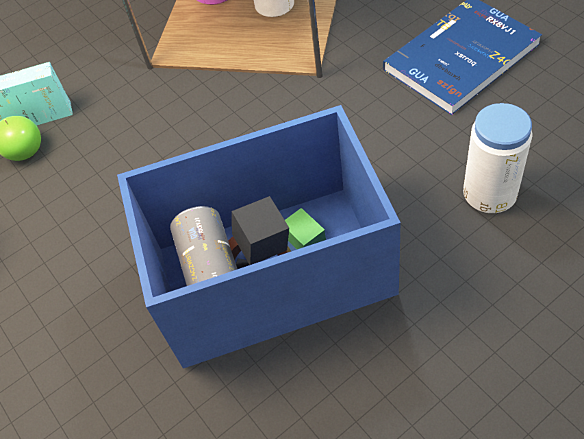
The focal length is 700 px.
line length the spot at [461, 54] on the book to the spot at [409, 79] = 9.9 cm.
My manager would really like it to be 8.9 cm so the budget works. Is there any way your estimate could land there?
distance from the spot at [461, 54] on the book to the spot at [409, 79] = 9.9 cm.
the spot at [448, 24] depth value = 120.1 cm.
